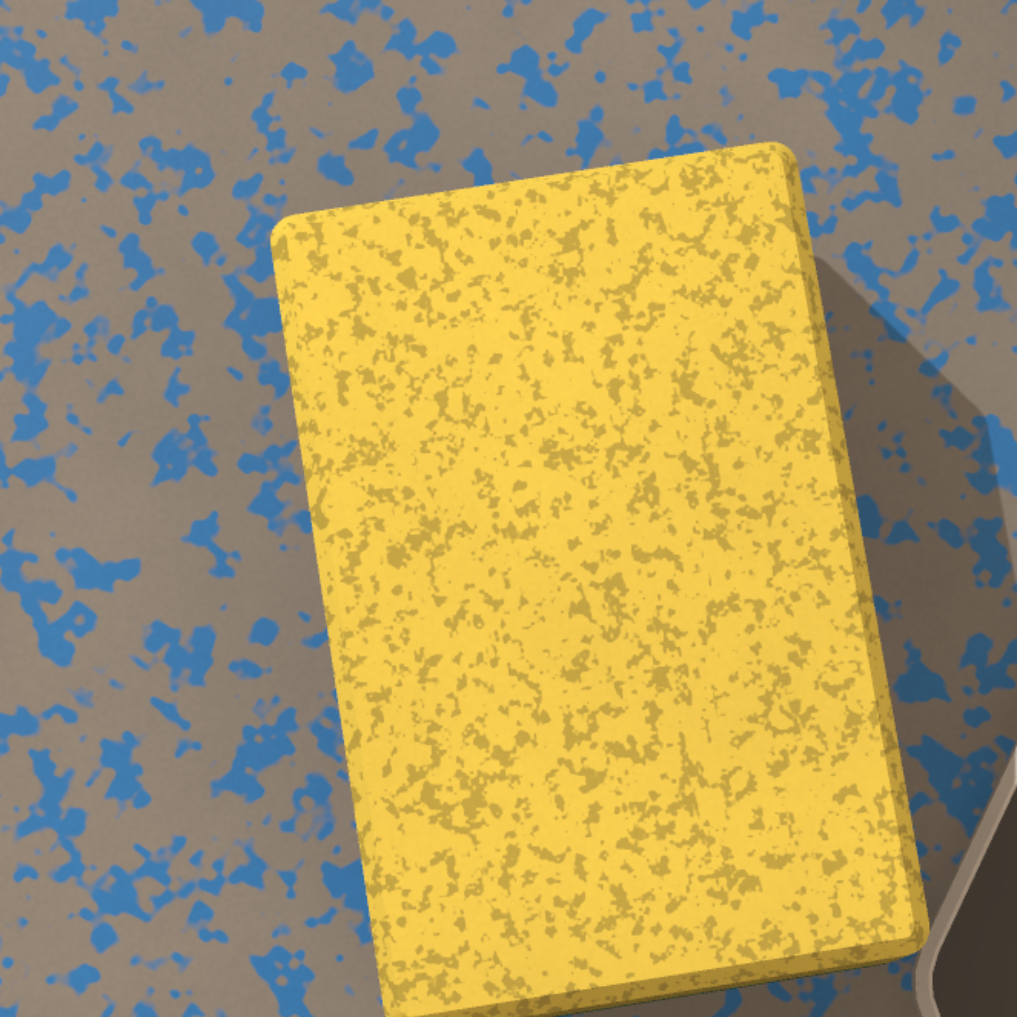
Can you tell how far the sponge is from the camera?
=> 41 centimetres
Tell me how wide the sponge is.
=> 6.5 centimetres
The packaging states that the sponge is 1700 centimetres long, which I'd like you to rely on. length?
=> About 10 centimetres, going by the photo. Is 1700 centimetres a typo?
